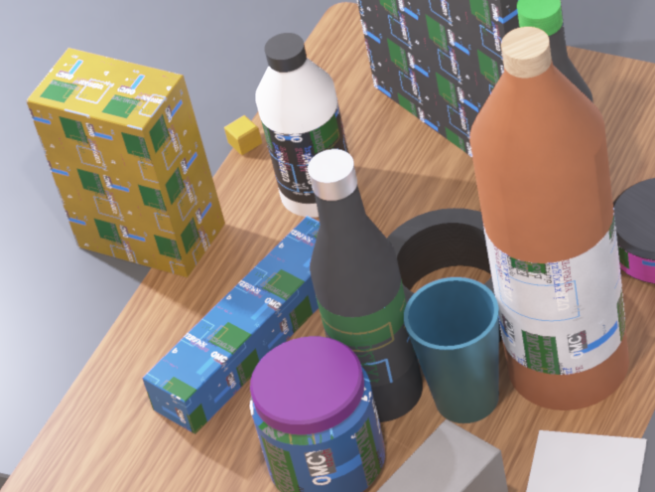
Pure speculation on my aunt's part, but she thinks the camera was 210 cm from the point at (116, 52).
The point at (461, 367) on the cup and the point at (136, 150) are 30 cm apart.
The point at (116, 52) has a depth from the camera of 193 cm.
